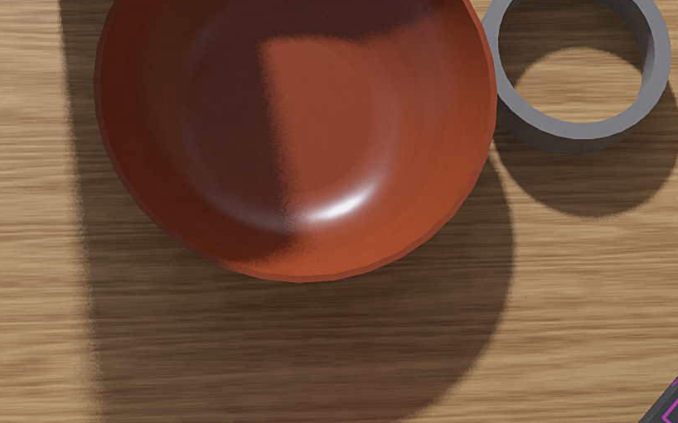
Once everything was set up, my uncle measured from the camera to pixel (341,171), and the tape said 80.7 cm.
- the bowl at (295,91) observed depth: 81.4 cm
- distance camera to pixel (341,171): 80.7 cm
